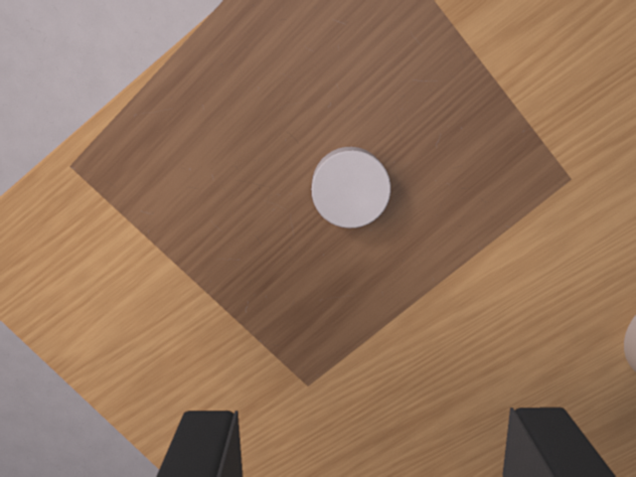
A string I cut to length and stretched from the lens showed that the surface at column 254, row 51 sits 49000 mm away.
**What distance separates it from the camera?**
It looks closer to 341 mm, so I'd double-check that 49000 mm.

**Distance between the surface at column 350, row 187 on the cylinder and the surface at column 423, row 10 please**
130 mm

